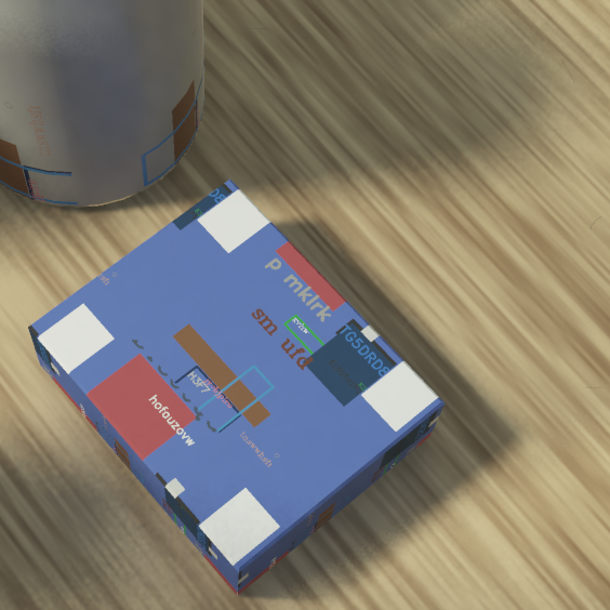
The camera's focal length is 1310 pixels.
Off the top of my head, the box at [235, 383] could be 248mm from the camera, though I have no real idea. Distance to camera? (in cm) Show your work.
Real size ≈ 8.8 cm
Endpoints: (130, 252), (345, 505)
Size in the image = √((345 − 130)² + (505 − 252)²) = 332 px
Depth = focal length × real size ÷ size in the image = 1310 × 8.8 ÷ 332 = 34.7 cm
